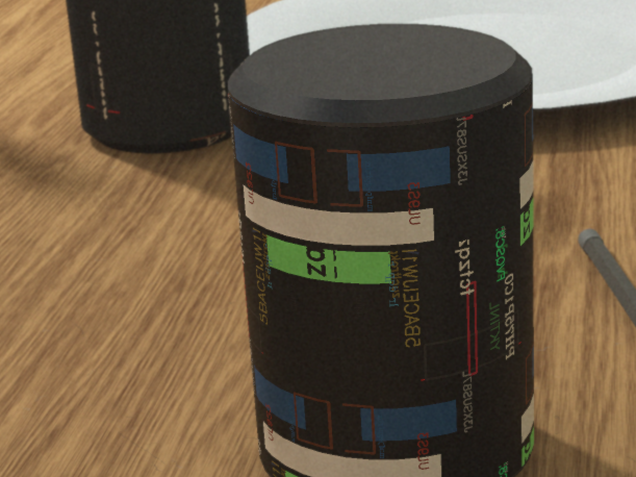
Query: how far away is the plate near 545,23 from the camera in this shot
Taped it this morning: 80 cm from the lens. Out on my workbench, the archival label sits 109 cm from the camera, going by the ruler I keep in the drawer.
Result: 80 cm
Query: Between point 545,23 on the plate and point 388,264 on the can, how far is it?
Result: 47.1 cm
